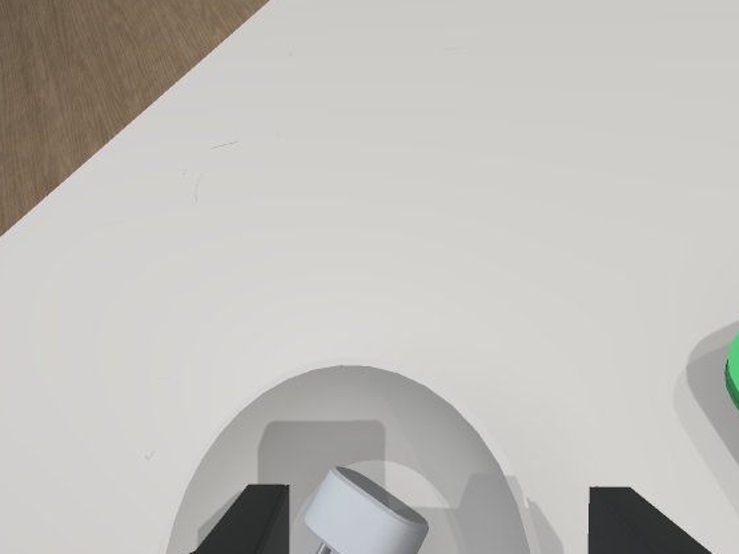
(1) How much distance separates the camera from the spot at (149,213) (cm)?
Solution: 36.2
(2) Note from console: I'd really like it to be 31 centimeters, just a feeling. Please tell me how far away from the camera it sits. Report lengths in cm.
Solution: 36.2
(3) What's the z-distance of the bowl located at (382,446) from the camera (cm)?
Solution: 22.1
